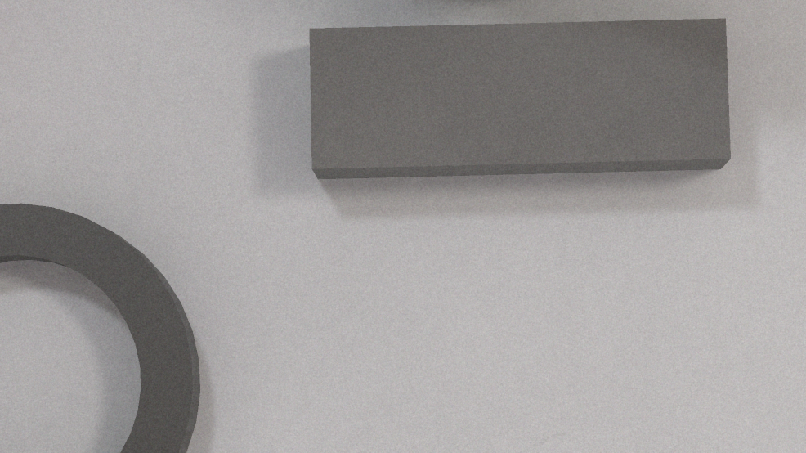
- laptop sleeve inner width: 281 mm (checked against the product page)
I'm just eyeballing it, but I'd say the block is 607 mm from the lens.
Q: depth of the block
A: I'd estimate 849 mm.
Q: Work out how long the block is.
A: 123 mm.
